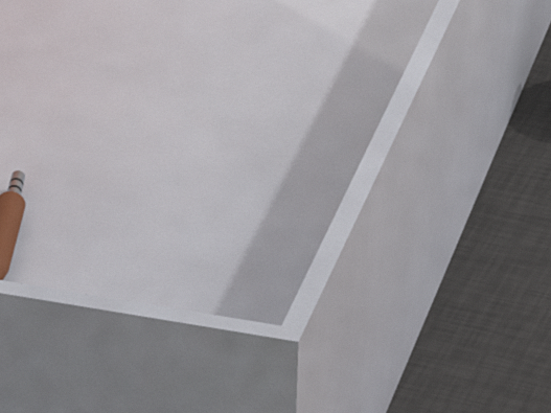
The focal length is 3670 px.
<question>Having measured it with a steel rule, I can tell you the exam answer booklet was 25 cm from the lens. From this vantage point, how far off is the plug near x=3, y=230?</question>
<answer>88.8 cm</answer>
